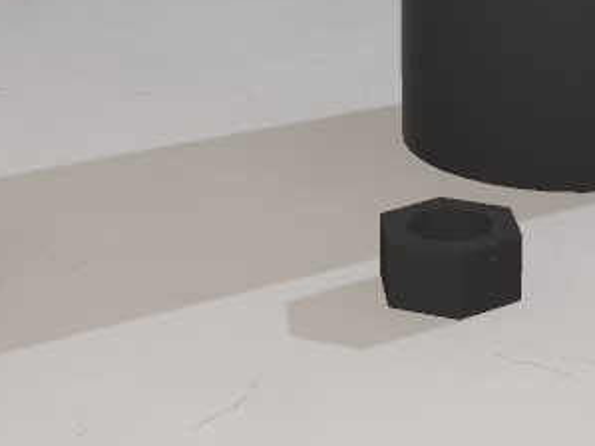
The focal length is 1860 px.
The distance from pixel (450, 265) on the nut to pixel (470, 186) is 53mm.
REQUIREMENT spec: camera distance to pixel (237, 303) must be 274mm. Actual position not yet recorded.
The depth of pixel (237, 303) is 268mm.
